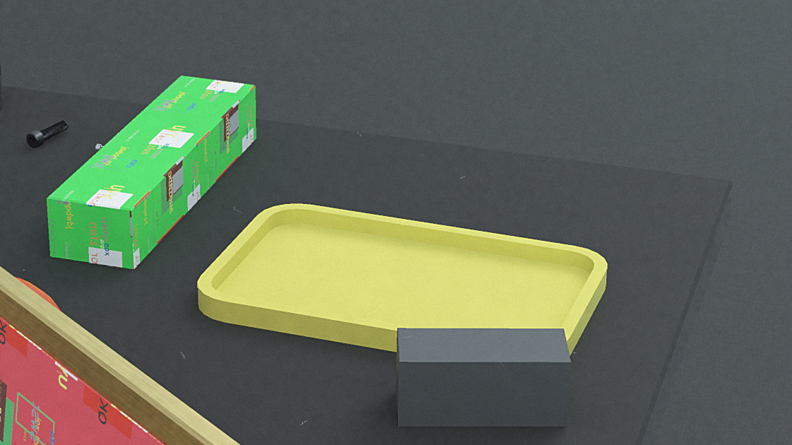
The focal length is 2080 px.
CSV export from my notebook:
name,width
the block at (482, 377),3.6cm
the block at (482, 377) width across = 3.6cm
